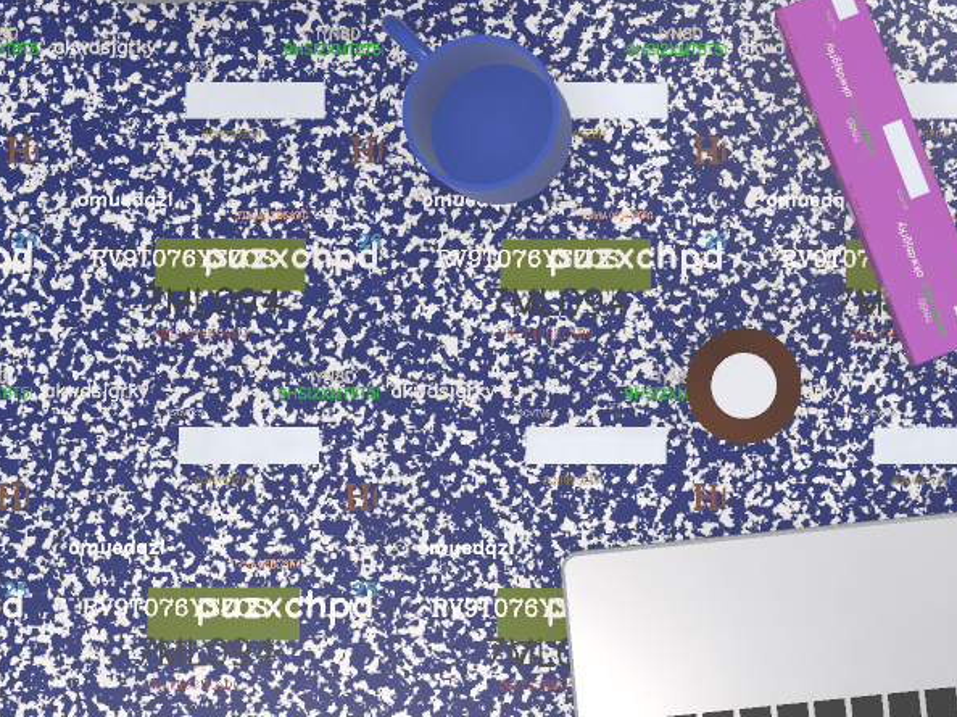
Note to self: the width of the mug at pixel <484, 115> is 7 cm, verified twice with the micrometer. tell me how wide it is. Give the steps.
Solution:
Physical size ≈ 7.0 cm (given)
There's nothing to calculate: the width is 7.0 cm.
